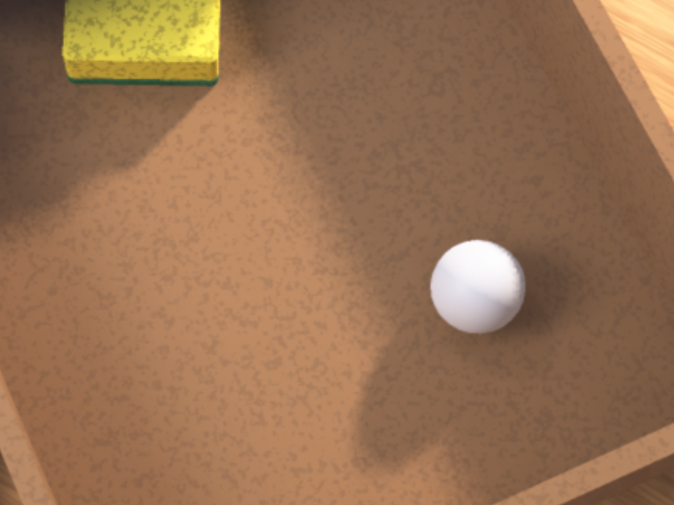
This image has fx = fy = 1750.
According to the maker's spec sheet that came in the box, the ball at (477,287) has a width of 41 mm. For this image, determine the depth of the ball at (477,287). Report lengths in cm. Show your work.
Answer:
True span ≈ 4.1 cm (from the question)
Edges: (431, 286), (524, 286)
Apparent span = 524 − 431 = 93 px
Depth = focal length × true span / apparent span = 1750 × 4.1 / 93 = 77.2 cm
